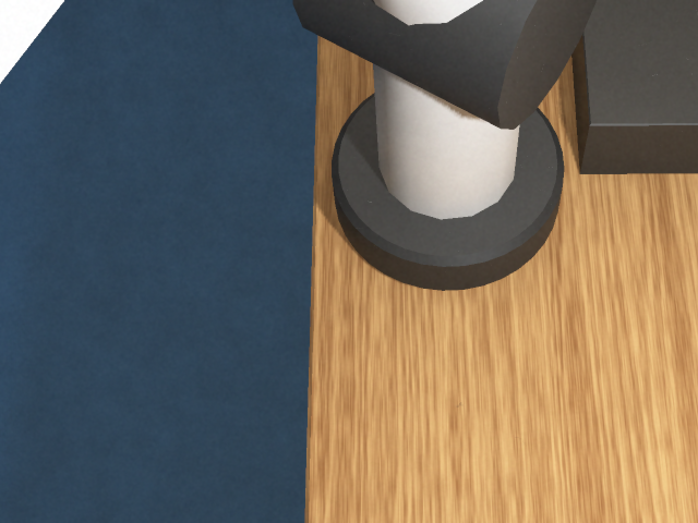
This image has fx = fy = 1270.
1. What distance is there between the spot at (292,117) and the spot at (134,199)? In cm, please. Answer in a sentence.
Taking depth into account, the spot at (292,117) and the spot at (134,199) are 25.7 cm apart.
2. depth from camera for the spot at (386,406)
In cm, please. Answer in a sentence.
Measured from the camera, the spot at (386,406) is 65.2 cm away.
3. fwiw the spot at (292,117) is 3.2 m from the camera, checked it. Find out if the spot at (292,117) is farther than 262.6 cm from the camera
Yes
